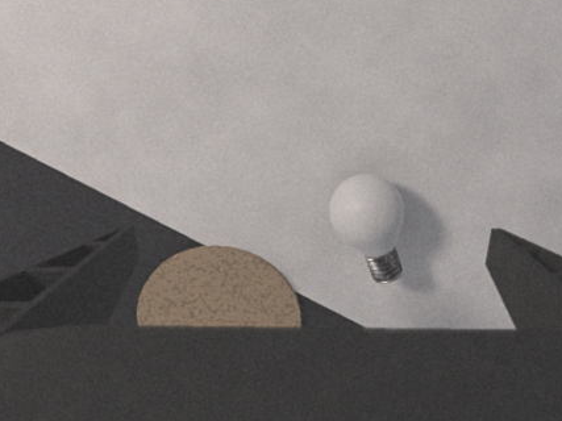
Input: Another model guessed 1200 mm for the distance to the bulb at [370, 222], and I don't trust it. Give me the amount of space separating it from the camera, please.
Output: 202 mm
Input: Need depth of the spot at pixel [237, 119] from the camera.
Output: 224 mm
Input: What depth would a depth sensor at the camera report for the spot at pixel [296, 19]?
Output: 203 mm
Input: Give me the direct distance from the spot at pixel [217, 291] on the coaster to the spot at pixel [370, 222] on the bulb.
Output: 105 mm
